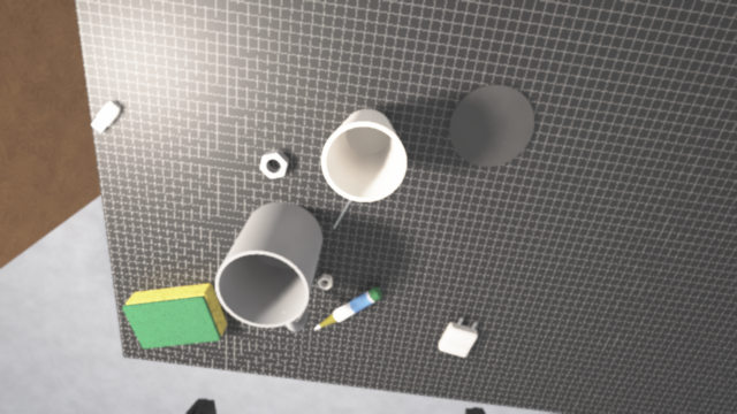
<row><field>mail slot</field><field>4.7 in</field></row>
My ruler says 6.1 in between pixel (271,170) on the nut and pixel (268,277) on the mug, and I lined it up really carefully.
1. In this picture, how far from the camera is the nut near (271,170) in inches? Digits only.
23.2
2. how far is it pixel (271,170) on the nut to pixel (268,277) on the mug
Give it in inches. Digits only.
6.1
